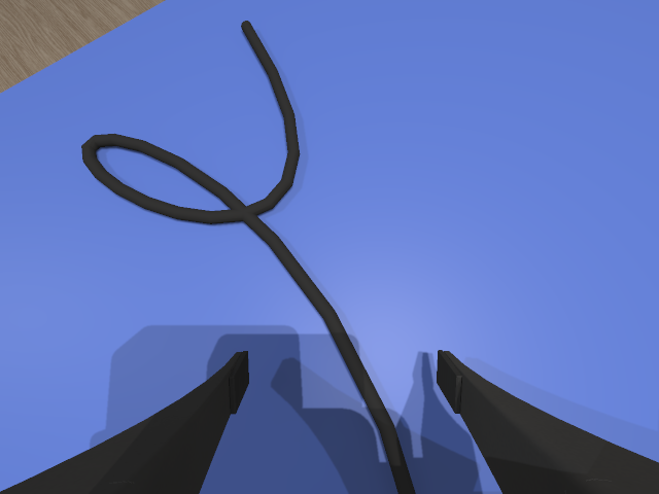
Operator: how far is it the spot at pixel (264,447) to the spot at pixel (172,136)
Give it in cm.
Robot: 14.6 centimeters
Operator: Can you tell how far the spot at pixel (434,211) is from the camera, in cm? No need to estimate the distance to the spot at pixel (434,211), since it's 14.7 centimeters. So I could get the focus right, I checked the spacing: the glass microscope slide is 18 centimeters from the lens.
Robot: 14.7 centimeters
